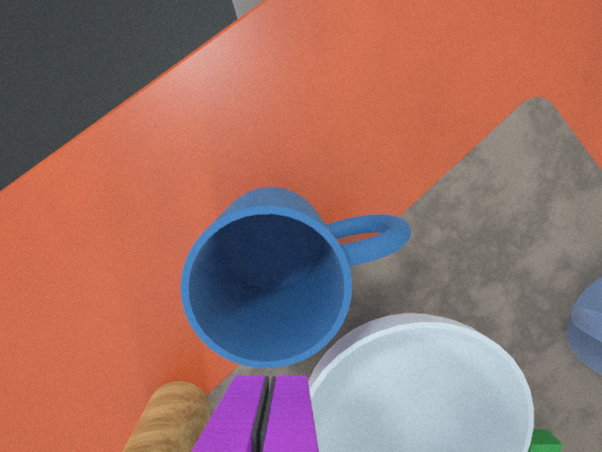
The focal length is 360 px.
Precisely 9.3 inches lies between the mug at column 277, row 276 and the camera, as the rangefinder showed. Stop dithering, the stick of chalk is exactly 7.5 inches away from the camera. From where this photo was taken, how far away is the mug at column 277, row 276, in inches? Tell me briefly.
Based on your figure, 9.3 inches.
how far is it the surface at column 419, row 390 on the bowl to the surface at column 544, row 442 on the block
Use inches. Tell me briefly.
Straight line: 3.9 inches.
